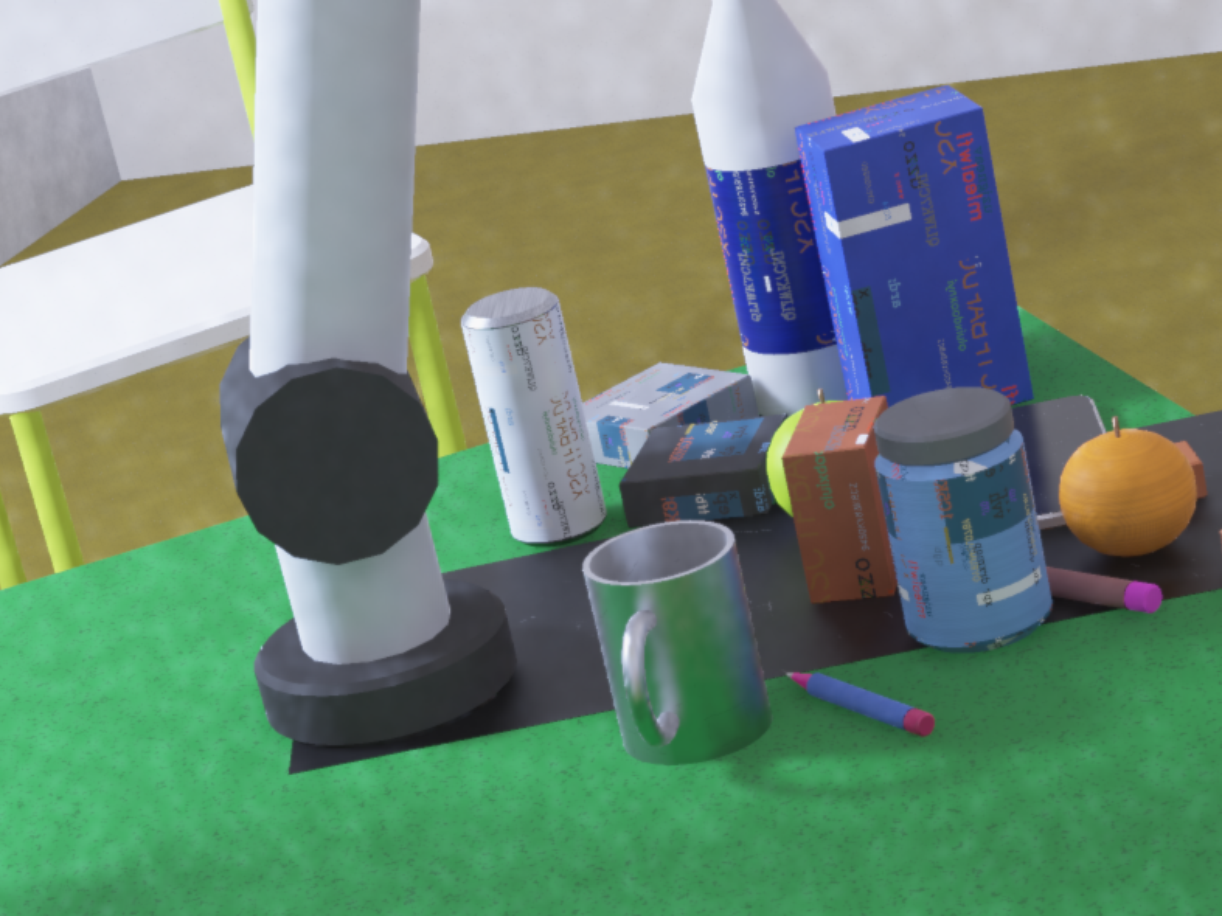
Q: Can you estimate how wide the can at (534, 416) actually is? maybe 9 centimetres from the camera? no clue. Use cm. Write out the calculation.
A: Depth ~ 180.7 cm
Edge pixels: (488, 428), (582, 406)
Apparent size = sqrt((582 - 488)**2 + (428 - 406)**2) = 97 px
Focal length ~ 3370 px
Physical size = depth * apparent size / focal length = 180.7 * 97 / 3370 = 5.2 cm
